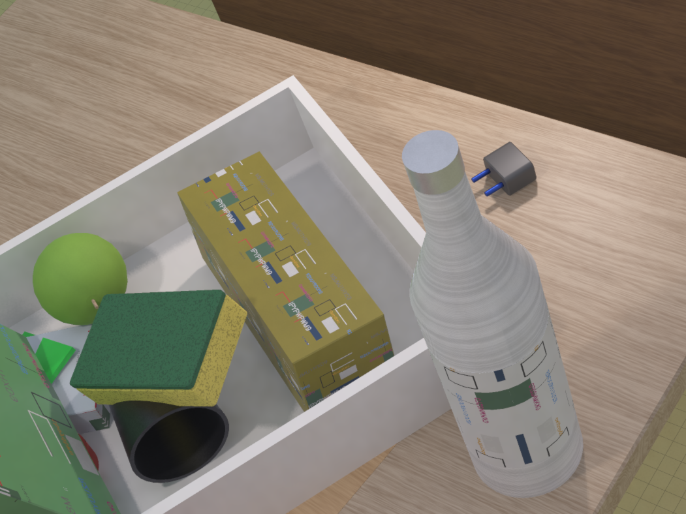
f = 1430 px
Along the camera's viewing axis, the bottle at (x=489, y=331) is 802 mm out.
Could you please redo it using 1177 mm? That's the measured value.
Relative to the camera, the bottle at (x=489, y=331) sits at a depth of 1177 mm.
